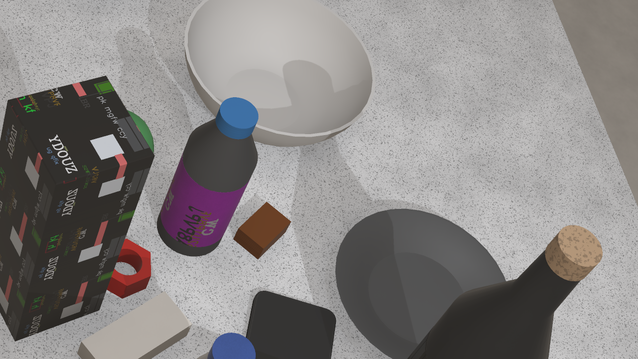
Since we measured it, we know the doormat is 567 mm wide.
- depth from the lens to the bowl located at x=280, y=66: 1136 mm.
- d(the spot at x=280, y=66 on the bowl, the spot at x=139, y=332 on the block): 342 mm.
